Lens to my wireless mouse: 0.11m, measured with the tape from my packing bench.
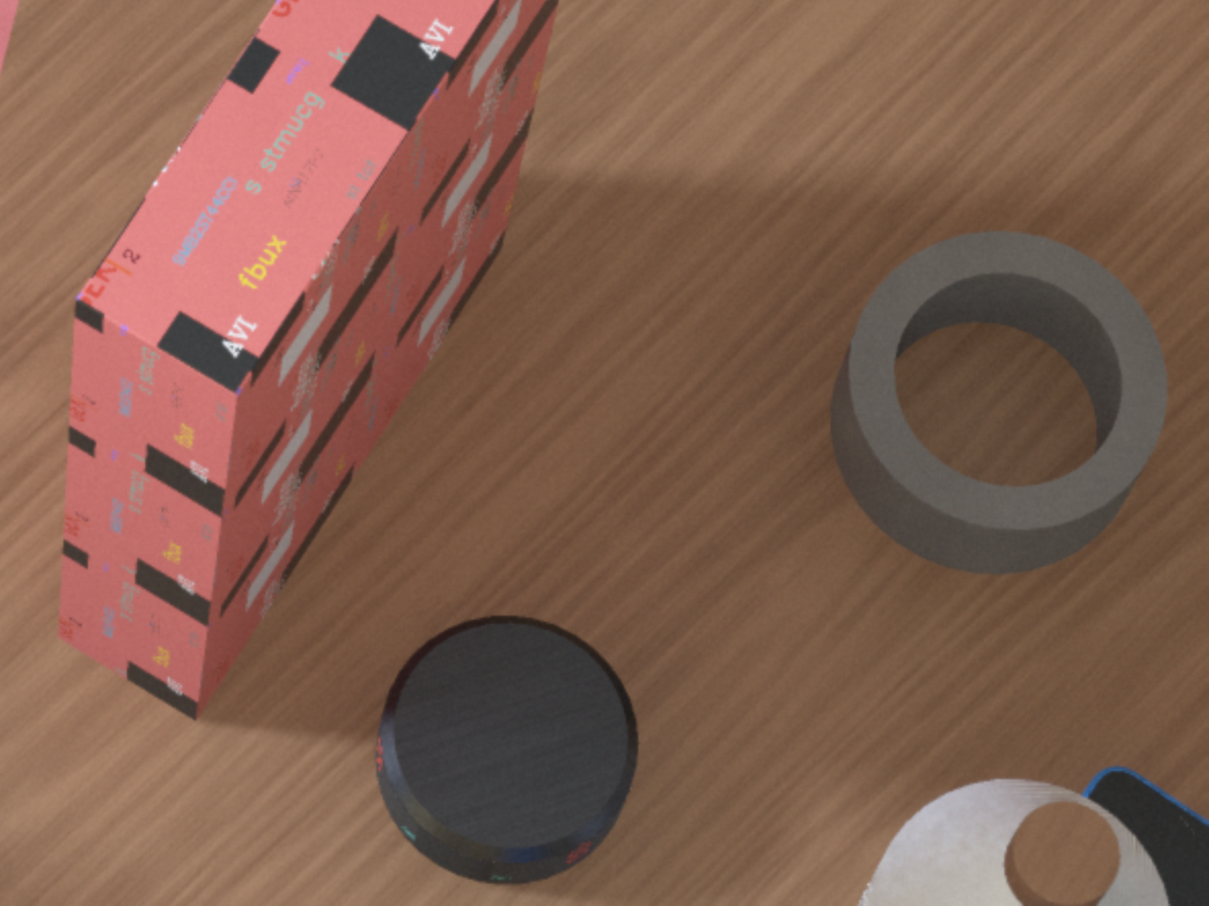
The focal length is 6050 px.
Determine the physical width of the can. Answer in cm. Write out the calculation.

Distance from the camera ≈ 198.8 cm
Edge pixels: (383, 709), (629, 791)
Size in pixels = √((629 − 383)² + (791 − 709)²) = 259 px
Real size = distance from the camera × size in pixels / focal length = 198.8 × 259 / 6050 = 8.5 cm
